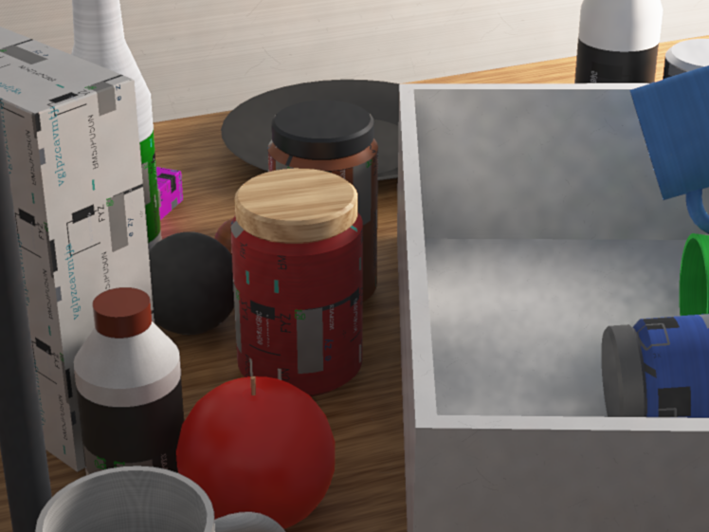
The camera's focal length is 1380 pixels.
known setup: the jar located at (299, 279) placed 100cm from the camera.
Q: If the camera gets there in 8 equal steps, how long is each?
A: 12.5cm
